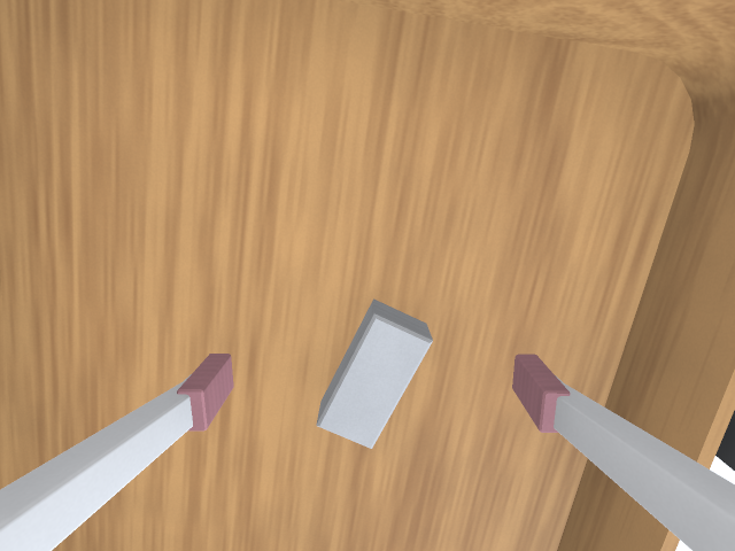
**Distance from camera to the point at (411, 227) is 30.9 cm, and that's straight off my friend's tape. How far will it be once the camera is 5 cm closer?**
That would be 25.9 cm.

